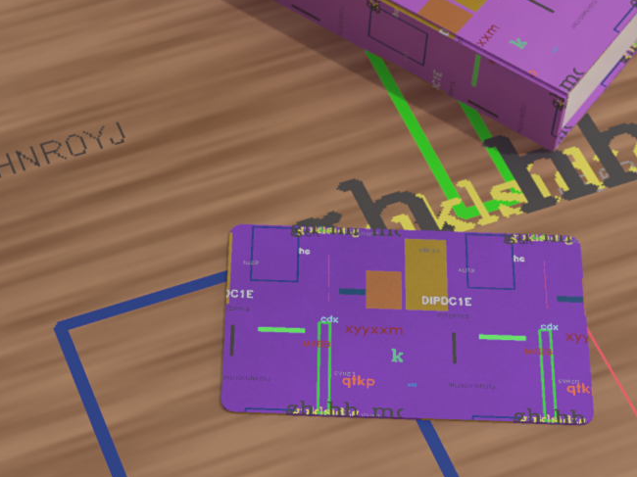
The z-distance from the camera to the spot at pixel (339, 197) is 49 cm.
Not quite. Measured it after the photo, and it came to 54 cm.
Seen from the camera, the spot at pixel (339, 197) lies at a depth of 54 cm.
